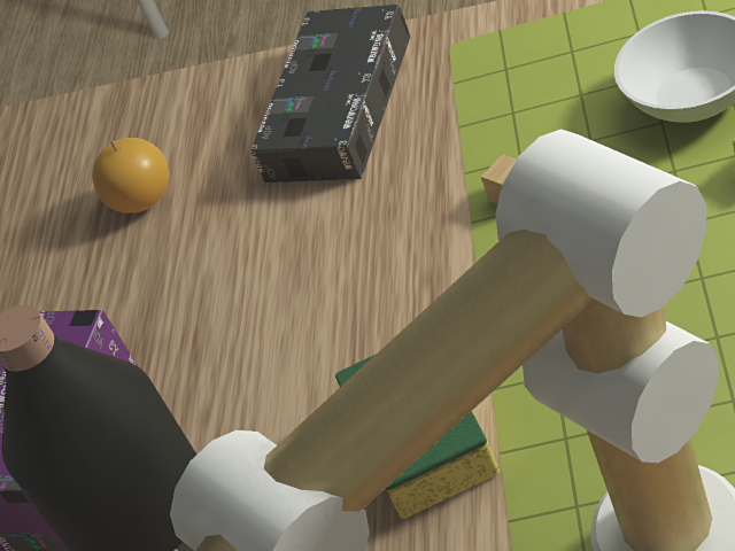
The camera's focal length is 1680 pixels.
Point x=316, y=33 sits 139.2 centimeters from the camera.
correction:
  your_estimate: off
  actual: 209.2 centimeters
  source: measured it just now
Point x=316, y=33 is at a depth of 209.2 centimeters.
